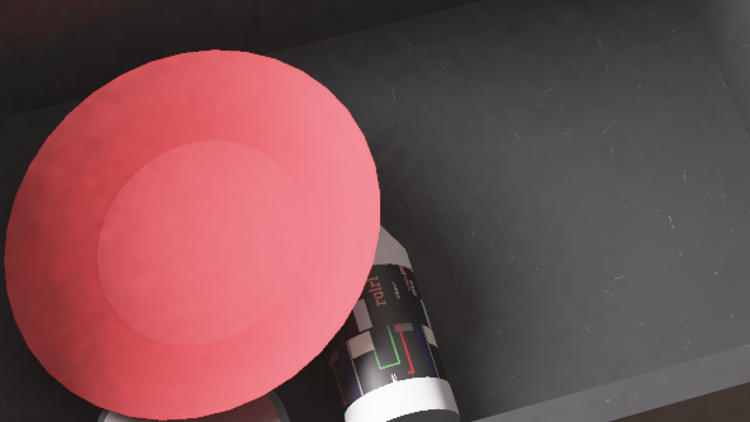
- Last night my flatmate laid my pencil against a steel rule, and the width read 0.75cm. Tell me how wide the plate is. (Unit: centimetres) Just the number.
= 17
